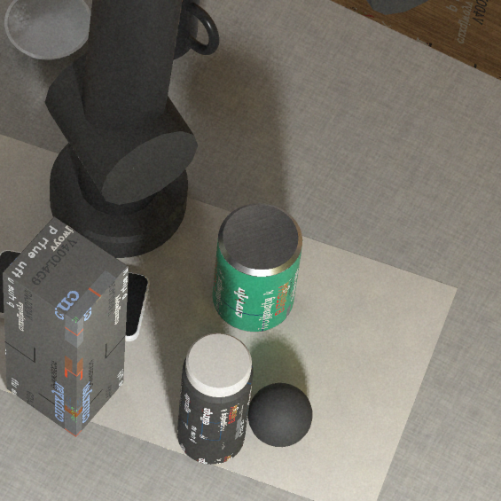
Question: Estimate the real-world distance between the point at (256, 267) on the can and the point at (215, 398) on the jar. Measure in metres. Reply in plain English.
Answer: Just about 0.14 metres.

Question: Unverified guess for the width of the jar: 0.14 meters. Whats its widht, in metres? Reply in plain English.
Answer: My estimate is 0.06 metres.

